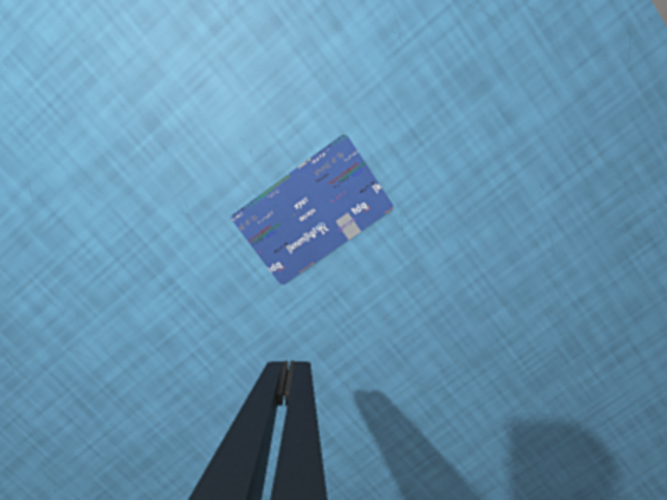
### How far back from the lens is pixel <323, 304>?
21 cm

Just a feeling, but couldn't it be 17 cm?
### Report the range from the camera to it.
21 cm

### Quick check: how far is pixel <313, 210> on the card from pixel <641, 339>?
23.1 cm

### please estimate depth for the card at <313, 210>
19.9 cm

